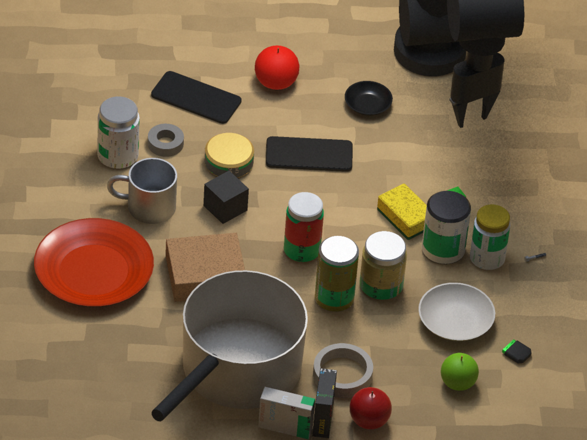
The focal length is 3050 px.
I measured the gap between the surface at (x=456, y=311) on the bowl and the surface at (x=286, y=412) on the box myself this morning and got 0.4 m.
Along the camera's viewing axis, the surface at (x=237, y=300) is 5.04 m out.
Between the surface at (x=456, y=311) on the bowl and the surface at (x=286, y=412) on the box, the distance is 0.4 m.
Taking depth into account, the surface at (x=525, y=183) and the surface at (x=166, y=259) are 0.66 m apart.
